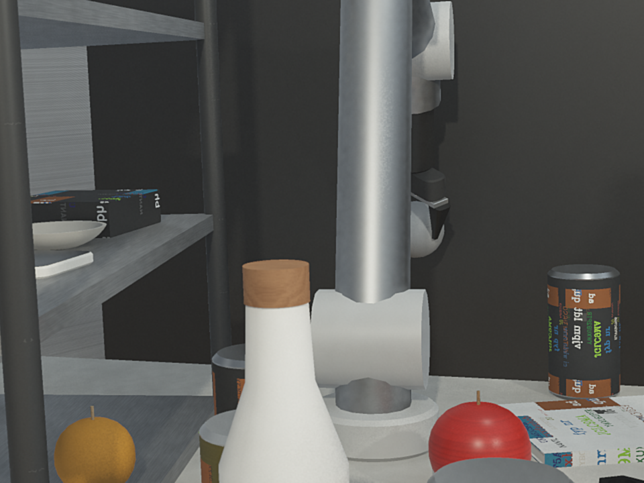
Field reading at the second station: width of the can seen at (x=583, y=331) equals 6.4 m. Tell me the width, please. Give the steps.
6.4 m can't be right, so I'll go by the picture.
Depth ≈ 112.7 cm
Endpoints: (548, 332), (619, 331)
Apparent size = sqrt((619 - 548)^2 + (332 - 331)^2) = 71 px
Focal length ≈ 1200 px
Real size = depth * apparent size / focal length = 112.7 * 71 / 1200 = 6.7 cm
